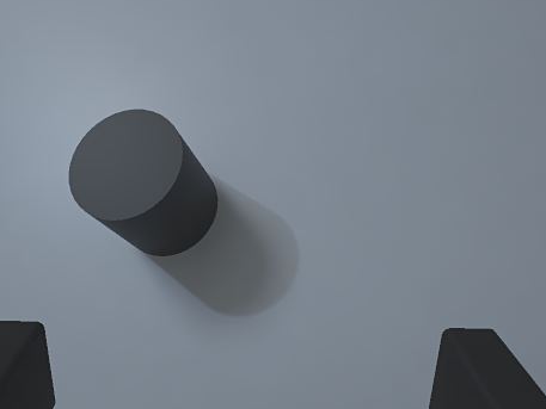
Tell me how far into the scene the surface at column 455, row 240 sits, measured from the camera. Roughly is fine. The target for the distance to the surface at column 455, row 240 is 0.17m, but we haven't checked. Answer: Roughly 0.19m
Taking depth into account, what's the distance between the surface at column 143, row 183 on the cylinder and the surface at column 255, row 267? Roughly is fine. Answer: Roughly 0.05m
